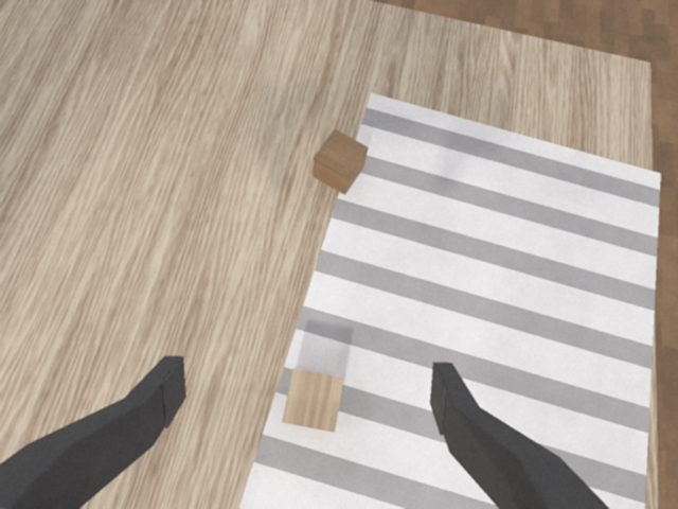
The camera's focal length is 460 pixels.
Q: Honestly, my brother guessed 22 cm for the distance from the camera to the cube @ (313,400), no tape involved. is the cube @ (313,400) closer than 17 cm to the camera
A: No
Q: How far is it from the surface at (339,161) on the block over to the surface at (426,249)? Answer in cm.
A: 8
